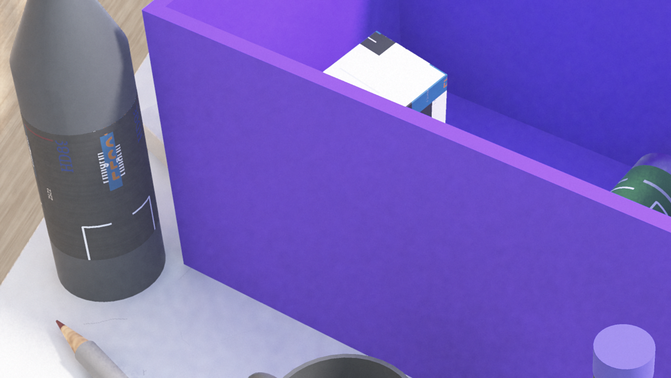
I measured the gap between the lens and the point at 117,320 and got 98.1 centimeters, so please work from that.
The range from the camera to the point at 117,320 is 98.1 centimeters.
